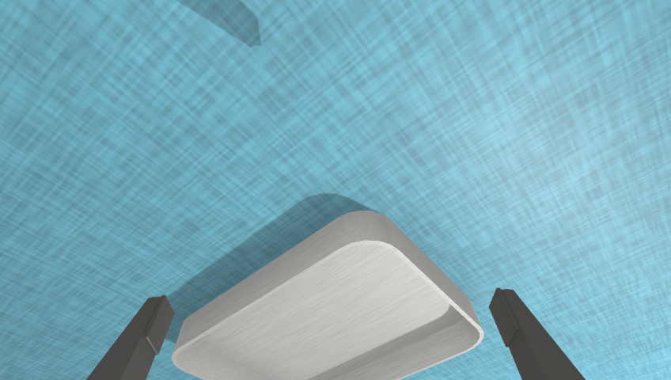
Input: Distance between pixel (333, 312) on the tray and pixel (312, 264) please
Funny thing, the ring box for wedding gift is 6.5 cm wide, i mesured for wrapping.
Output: 8.5 cm
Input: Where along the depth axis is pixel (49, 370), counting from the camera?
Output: 30.3 cm
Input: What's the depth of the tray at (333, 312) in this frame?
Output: 26.8 cm
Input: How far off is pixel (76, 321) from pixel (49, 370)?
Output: 8.7 cm
